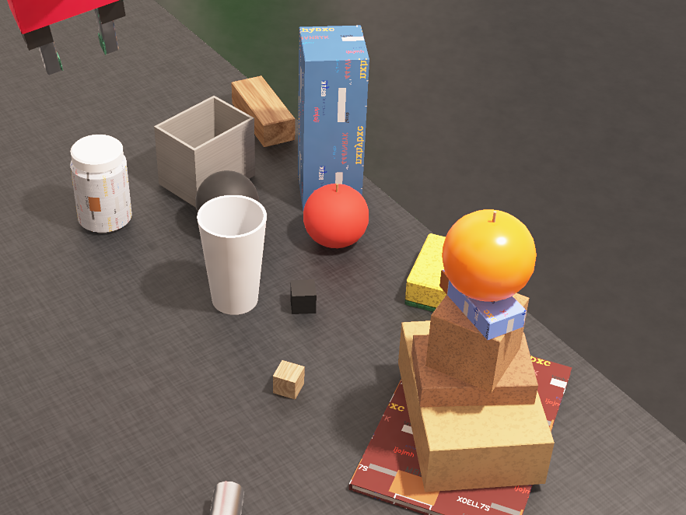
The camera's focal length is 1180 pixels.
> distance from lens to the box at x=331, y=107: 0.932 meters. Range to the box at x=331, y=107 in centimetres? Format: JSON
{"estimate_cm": 93.2}
